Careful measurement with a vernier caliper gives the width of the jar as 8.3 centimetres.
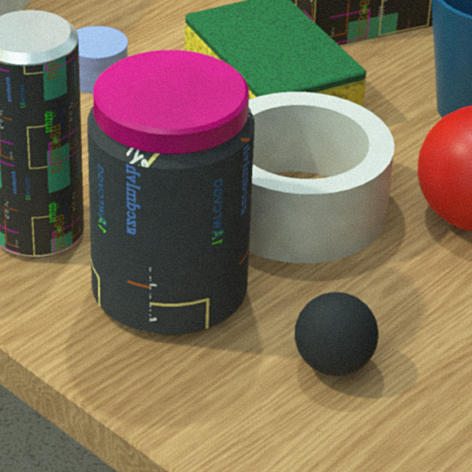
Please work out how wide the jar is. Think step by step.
Actual size ≈ 8.3 cm, as given
Answer: 8.3 cm
